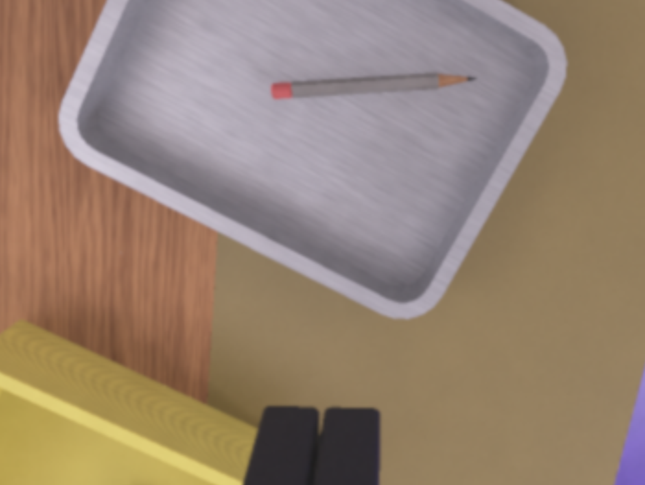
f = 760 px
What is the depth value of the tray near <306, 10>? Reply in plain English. That's 363 millimetres.
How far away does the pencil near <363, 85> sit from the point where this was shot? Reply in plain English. That's 362 millimetres.
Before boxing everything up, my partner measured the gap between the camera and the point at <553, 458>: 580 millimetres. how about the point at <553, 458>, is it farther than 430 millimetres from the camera Yes
